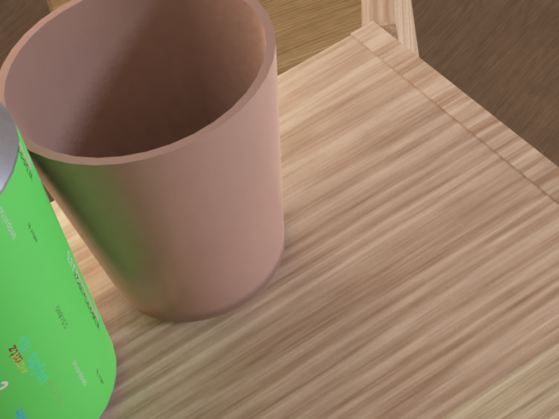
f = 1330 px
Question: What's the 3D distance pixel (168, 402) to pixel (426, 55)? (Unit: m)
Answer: approx 2.052 m

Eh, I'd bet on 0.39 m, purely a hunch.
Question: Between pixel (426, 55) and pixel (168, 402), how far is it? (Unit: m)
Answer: Looks like 2.052 m.

